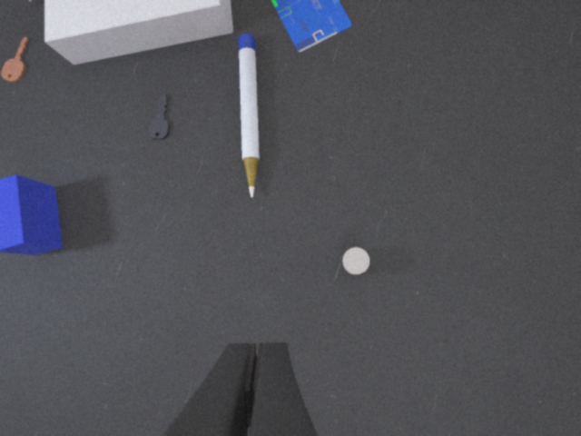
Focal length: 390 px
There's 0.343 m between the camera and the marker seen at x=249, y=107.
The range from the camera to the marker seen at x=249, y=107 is 0.343 m.
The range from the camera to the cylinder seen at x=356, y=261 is 0.299 m.
